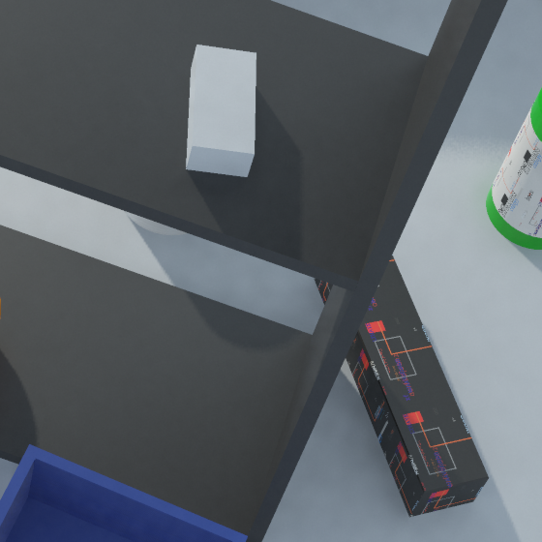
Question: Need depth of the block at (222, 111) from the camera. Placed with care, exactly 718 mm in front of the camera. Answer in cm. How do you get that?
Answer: Depth ≈ 71.8 cm (from the question)
Answer: 71.8 cm
